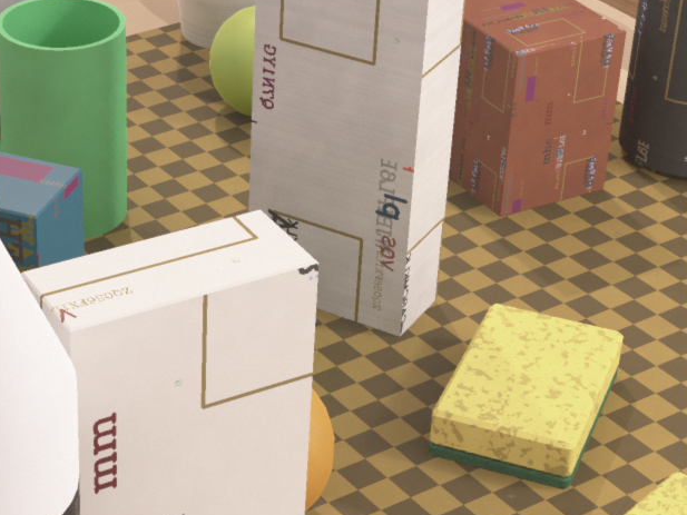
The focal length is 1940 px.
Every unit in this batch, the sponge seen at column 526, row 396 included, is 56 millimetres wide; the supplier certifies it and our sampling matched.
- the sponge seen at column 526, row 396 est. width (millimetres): 56
